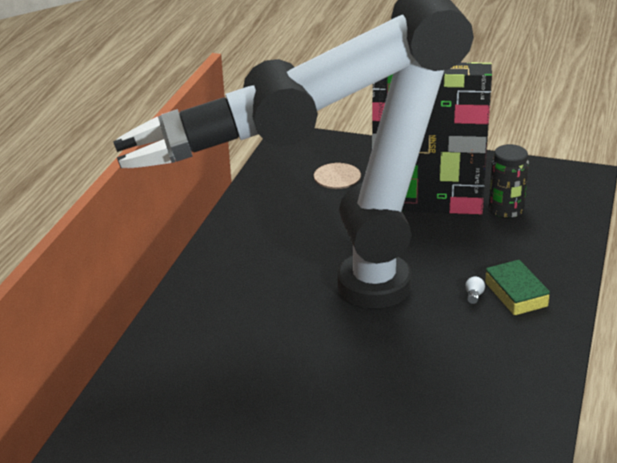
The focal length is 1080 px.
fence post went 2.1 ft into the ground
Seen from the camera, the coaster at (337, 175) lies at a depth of 6.8 ft.
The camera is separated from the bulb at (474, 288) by 5.6 ft.
